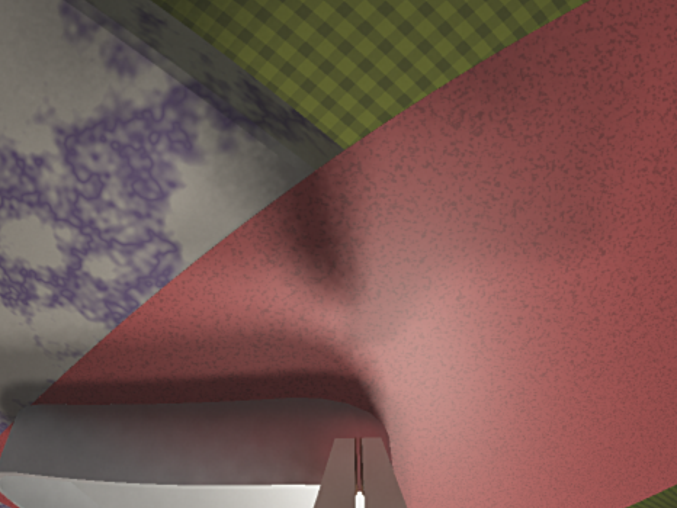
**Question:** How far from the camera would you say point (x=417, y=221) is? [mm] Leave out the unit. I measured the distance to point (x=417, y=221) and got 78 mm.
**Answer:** 78

